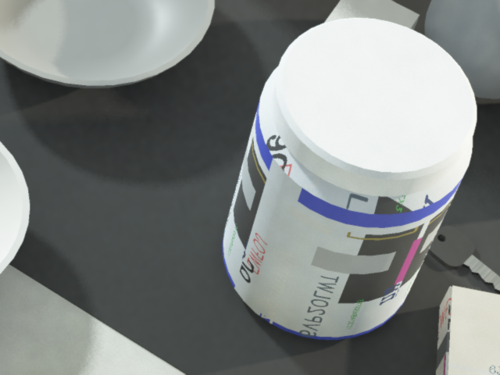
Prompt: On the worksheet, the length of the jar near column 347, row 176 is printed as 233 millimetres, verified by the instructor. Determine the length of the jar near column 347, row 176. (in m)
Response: It's 0.233 meters long.

